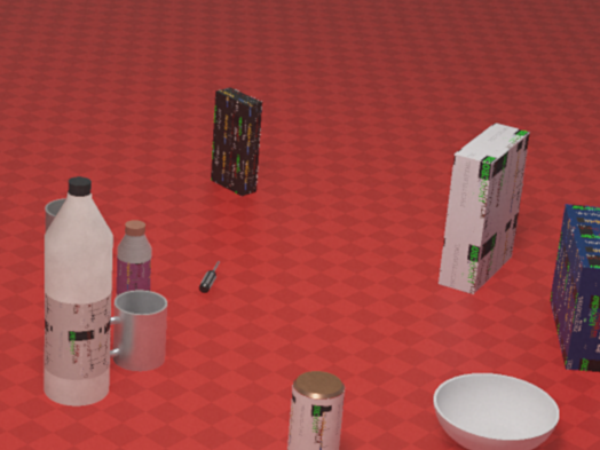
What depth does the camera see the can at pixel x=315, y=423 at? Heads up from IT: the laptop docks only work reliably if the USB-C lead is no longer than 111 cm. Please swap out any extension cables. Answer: 194 cm
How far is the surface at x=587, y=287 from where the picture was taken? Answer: 222 cm
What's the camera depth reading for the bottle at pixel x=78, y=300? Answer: 203 cm
